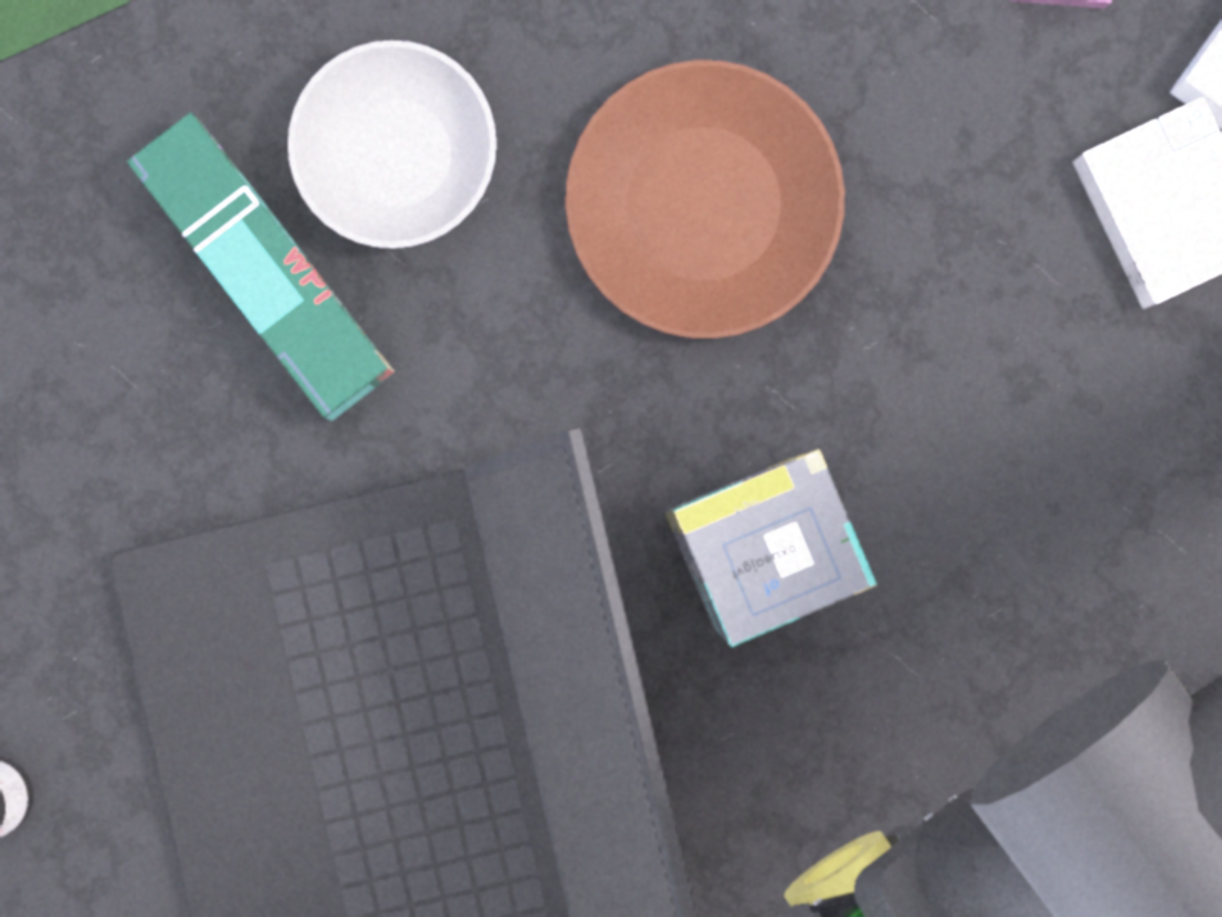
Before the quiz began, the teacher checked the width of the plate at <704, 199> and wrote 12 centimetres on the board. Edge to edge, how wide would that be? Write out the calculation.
True size = 12.0 cm (your figure)
No estimate is needed, so the answer is 12.0 cm.
